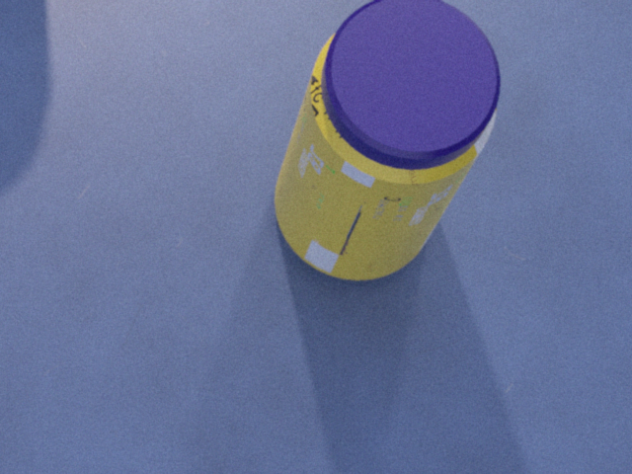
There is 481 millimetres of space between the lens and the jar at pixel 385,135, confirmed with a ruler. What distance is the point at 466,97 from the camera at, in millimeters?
487 millimetres
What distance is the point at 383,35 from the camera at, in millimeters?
490 millimetres
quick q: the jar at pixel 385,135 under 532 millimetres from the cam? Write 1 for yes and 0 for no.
1
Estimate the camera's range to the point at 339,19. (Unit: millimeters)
608 millimetres
